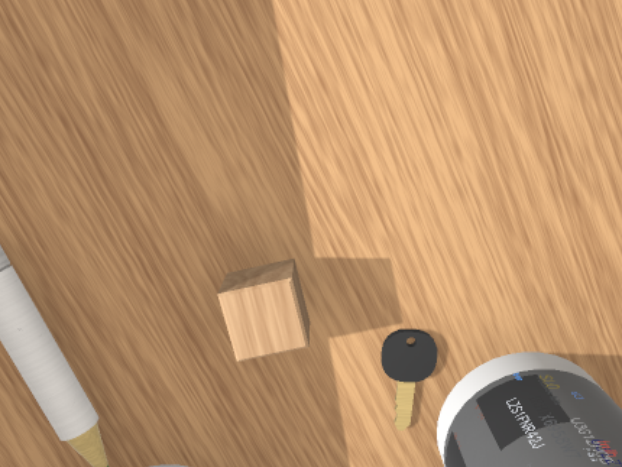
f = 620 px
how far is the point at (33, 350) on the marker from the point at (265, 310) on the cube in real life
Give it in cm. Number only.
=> 8.8
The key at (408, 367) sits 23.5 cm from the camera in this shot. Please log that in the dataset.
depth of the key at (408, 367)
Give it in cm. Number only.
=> 23.5
